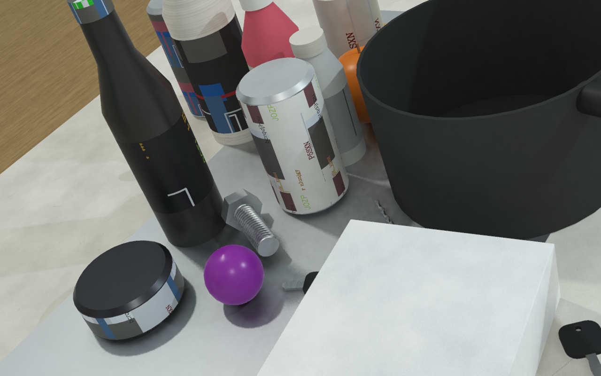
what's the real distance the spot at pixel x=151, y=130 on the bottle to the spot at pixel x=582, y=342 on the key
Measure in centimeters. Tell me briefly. Somewhere around 34.9 centimetres.
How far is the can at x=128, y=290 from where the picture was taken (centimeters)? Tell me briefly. About 60.2 centimetres from the camera.
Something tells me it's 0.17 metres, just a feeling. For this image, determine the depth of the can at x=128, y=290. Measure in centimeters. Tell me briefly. Depth: 60.2 centimetres.
